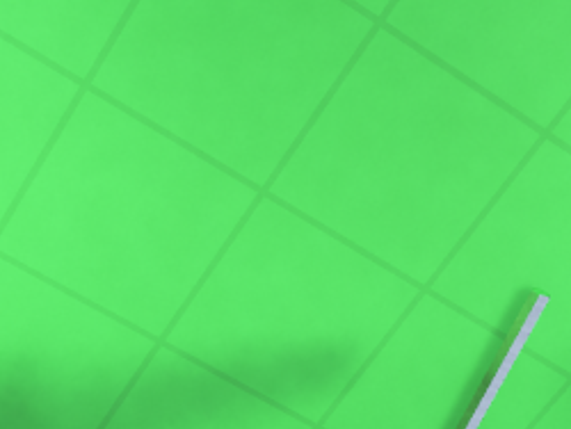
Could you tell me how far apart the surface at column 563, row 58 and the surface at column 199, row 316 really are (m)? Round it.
Around 0.07 metres, point to point.
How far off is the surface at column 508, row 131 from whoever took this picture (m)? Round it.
It's 0.13 metres away.
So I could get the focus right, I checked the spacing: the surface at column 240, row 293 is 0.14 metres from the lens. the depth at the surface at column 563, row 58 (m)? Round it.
That's 0.13 metres.
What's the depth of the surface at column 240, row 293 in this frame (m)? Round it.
According to the information above, 0.14 metres.
